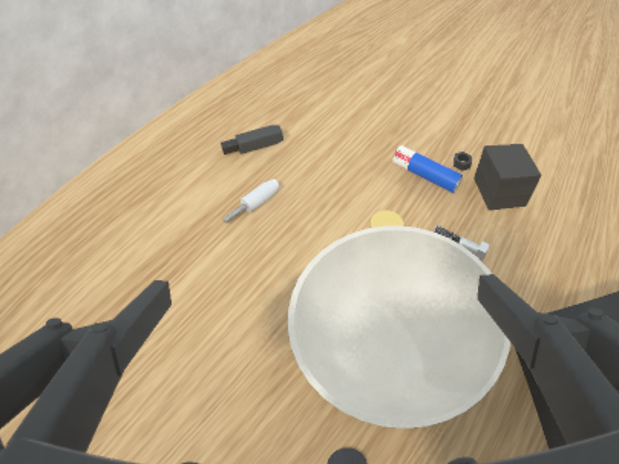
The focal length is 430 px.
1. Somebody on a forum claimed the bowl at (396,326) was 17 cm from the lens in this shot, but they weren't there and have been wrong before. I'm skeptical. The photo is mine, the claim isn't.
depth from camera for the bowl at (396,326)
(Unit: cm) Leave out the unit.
22.6
